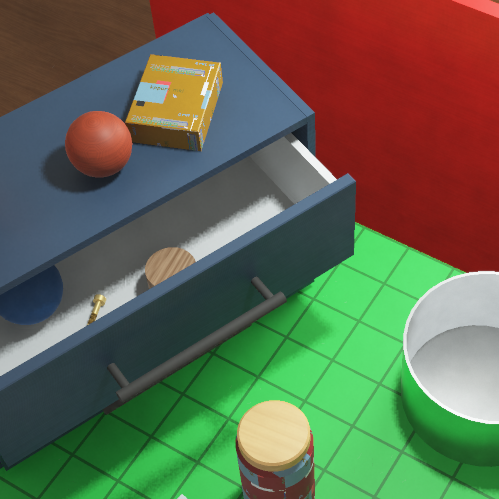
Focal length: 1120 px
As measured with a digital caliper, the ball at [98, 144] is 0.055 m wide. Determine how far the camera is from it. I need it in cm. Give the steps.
Real span = 5.5 cm, as given
Edges: (65, 144), (131, 144)
Span in pixels = 131 − 65 = 66 px
Distance = focal length × real span ÷ span in pixels = 1120 × 5.5 ÷ 66 = 93.3 cm
